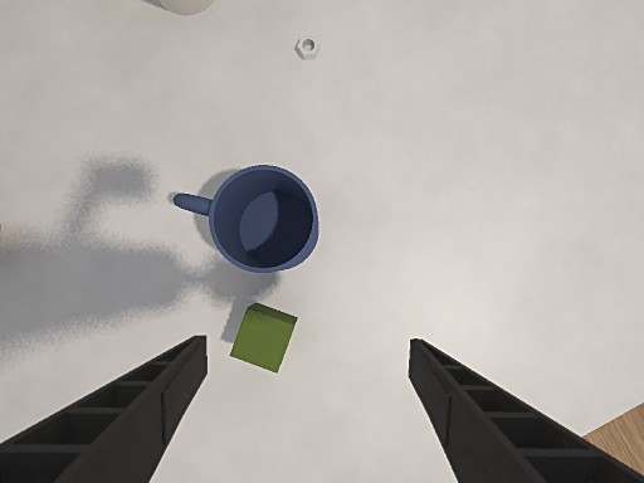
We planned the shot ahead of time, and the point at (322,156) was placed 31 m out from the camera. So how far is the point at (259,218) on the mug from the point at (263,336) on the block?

9.7 centimeters

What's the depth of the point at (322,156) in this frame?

That 31 m doesn't fit this picture. I'd estimate 31 centimeters.

